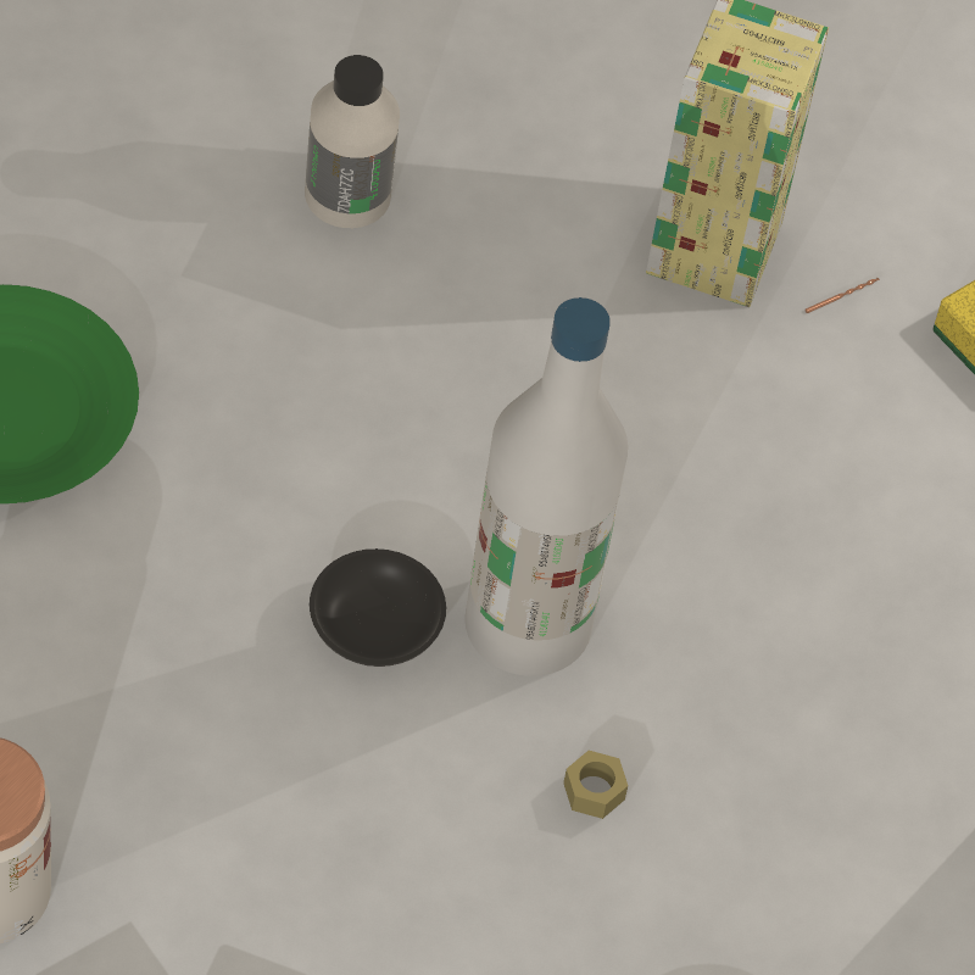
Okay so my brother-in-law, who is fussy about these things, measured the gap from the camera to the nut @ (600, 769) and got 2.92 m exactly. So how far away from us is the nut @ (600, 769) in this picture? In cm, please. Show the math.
Depth = 292.0 cm, as given
No estimate is needed, so the answer is 292.0 cm.
